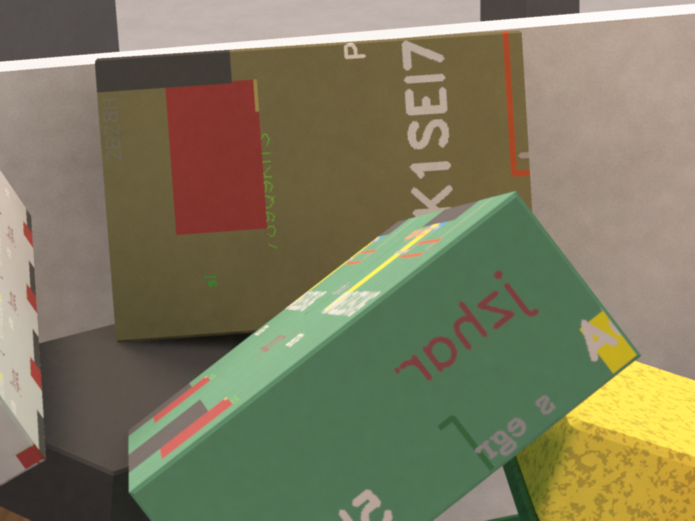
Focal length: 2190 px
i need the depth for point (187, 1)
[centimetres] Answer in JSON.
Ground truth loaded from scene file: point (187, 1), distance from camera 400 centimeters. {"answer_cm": 400}
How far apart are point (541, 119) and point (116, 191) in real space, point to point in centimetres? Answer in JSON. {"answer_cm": 17.1}
